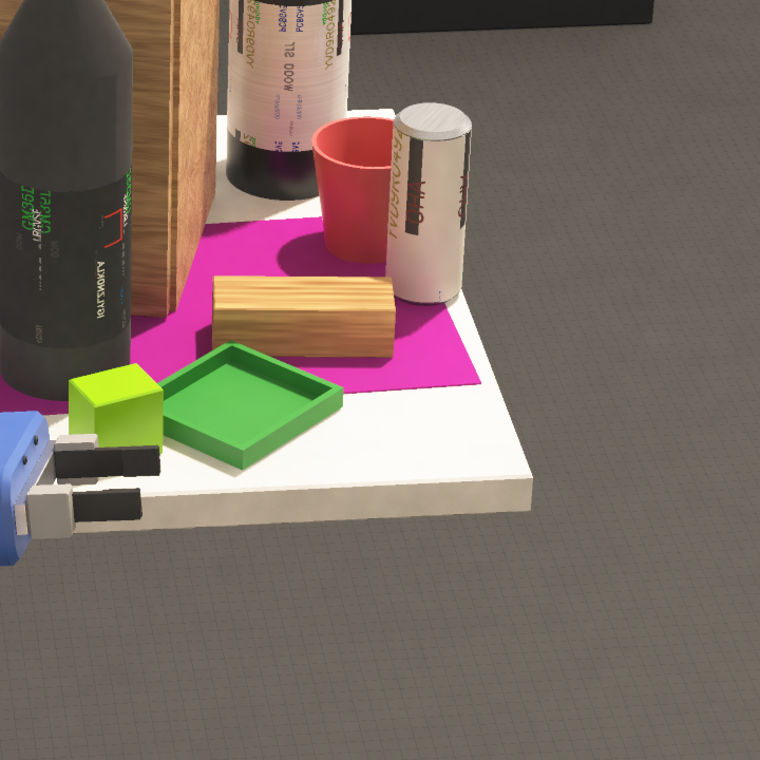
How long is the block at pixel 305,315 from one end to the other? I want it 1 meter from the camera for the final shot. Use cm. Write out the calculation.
Depth ≈ 233.2 cm
Edge pixels: (212, 316), (395, 317)
Size in the image = √((395 - 212)² + (317 - 316)²) = 183 px
Focal length ≈ 3480 px
True size = depth · size in the image / focal length = 233.2 · 183 / 3480 = 12.3 cm
